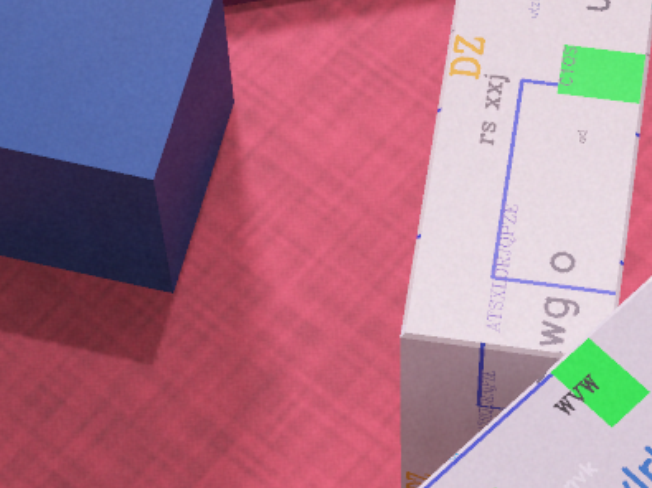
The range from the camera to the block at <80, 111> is 64 cm.
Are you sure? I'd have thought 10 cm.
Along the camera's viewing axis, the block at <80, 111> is 64 cm out.
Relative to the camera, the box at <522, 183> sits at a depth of 49 cm.
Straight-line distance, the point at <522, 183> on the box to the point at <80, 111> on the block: 17 cm.
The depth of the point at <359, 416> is 66 cm.
